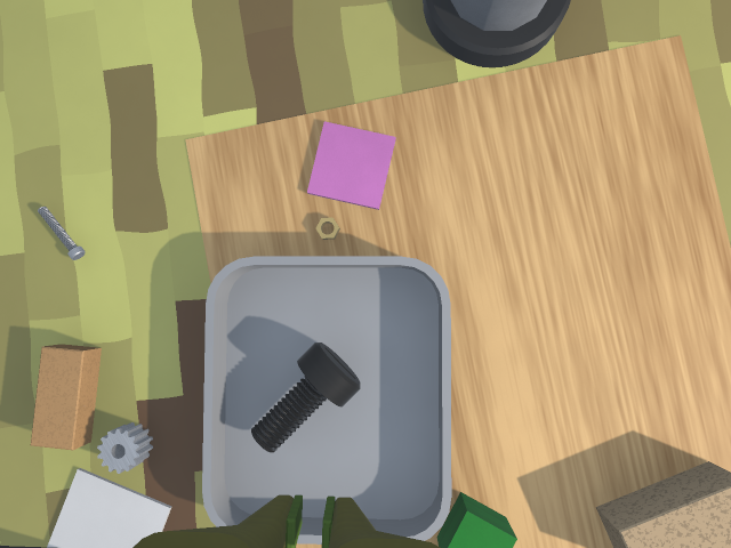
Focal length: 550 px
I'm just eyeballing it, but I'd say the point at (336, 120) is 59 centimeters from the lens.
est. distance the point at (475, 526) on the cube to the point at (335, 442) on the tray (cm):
9.4
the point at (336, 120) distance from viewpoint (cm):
35.3
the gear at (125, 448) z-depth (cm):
33.1
